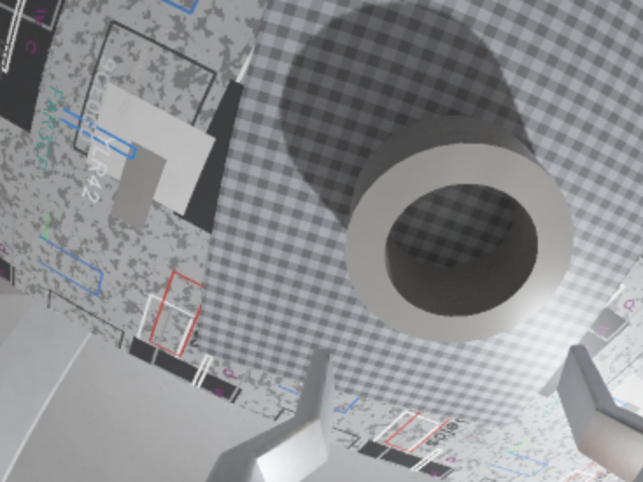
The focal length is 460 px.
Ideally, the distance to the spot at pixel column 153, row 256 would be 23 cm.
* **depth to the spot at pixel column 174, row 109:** 24 cm.
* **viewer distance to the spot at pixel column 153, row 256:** 30 cm.
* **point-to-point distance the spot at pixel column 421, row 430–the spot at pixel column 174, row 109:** 31 cm.
